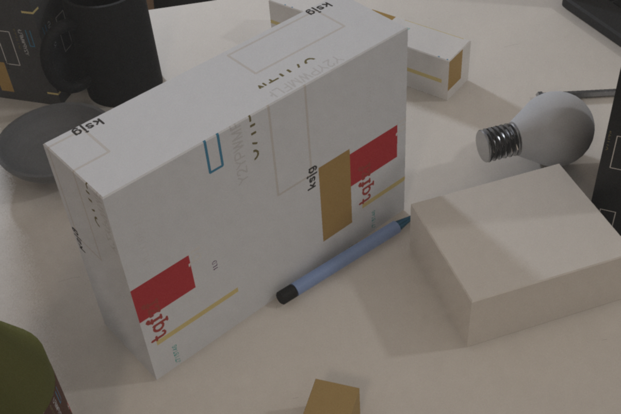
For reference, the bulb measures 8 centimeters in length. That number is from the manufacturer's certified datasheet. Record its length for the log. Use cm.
8 centimetres.
